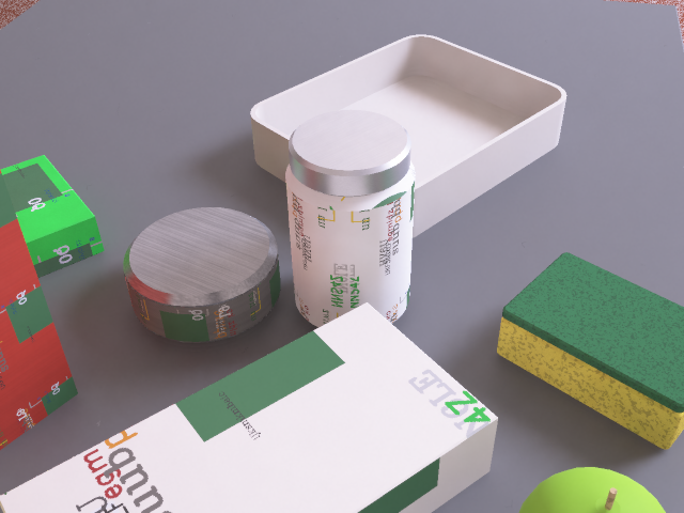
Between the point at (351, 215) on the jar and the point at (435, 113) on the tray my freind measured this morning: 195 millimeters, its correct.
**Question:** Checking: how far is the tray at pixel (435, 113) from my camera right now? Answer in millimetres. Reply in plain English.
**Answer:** The tray at pixel (435, 113) sits 460 millimeters from the camera.

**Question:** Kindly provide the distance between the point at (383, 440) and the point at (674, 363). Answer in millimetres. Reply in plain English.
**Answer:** The straight-line distance between the point at (383, 440) and the point at (674, 363) is 109 millimeters.

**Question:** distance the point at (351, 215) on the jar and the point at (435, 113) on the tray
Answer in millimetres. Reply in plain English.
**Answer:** The 3D distance between the point at (351, 215) on the jar and the point at (435, 113) on the tray comes to 195 millimeters.

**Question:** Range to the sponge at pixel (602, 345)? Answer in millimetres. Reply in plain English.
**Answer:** The camera is separated from the sponge at pixel (602, 345) by 286 millimeters.

